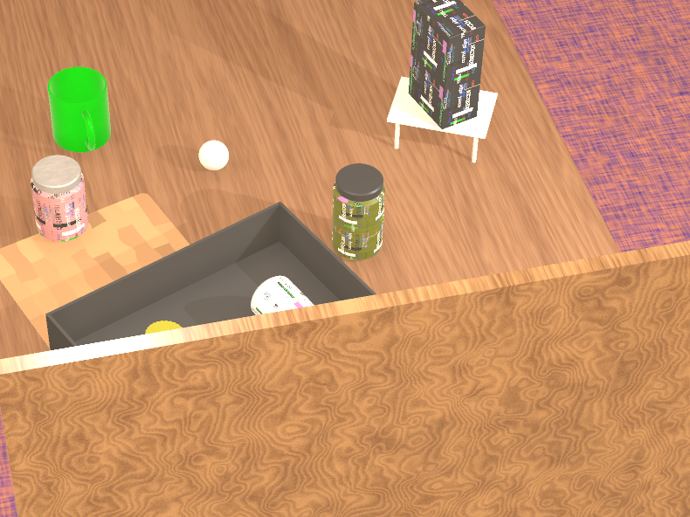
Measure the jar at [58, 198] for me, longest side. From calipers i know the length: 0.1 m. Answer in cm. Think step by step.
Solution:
True span = 10.0 cm, as given
Answer: 10.0 cm
